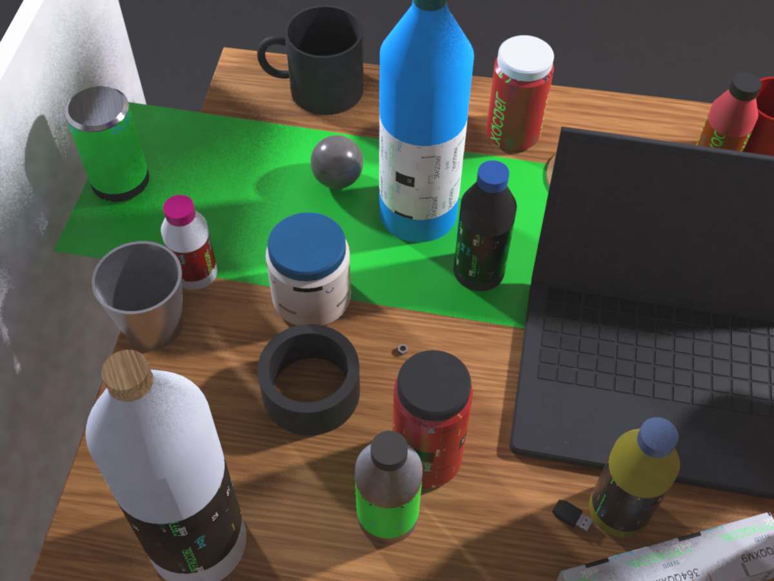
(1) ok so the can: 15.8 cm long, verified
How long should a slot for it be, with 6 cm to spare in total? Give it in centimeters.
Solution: 21.8 cm
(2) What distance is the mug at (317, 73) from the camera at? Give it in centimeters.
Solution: 137.8 cm
